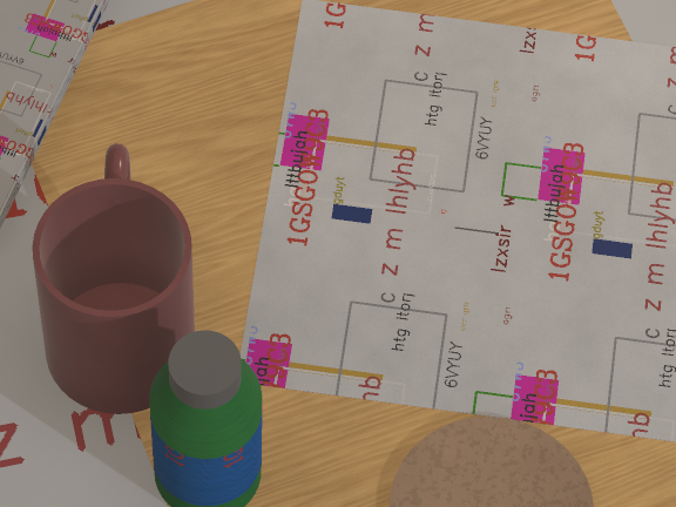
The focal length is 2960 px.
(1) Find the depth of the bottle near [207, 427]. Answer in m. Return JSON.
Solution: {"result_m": 1.23}
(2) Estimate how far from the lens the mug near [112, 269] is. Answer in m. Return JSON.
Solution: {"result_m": 1.34}
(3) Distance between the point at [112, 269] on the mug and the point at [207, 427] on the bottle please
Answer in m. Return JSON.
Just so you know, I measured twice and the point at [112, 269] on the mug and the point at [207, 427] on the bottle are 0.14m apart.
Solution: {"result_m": 0.14}
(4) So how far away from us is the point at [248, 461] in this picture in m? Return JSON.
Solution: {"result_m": 1.3}
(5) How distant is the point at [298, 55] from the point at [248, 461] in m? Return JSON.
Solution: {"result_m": 0.25}
